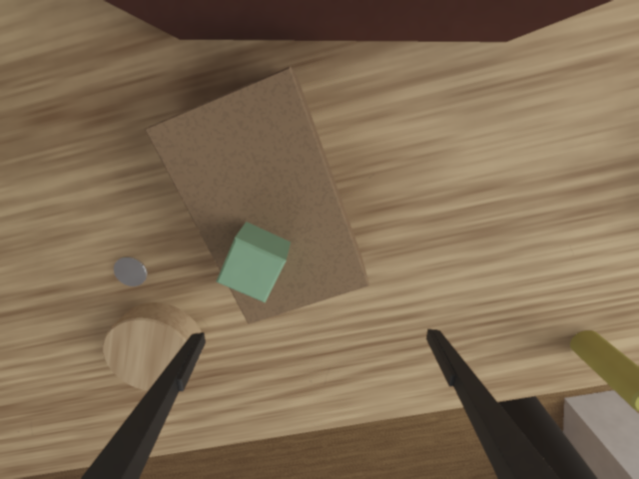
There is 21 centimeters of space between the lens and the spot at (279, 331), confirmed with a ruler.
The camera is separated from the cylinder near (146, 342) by 19 centimeters.
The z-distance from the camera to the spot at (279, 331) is 21 centimeters.
